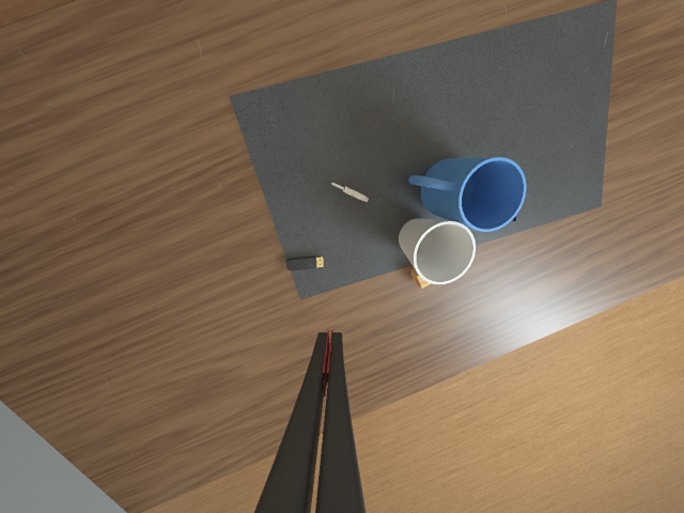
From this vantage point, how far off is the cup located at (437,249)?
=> Depth: 38 cm.
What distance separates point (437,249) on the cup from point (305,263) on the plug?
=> I get 18 cm.
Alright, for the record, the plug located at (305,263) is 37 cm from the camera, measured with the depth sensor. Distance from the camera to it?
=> 37 cm.
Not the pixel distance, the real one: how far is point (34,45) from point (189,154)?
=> 15.7 cm
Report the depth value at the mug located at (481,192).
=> 36.3 cm from the camera.
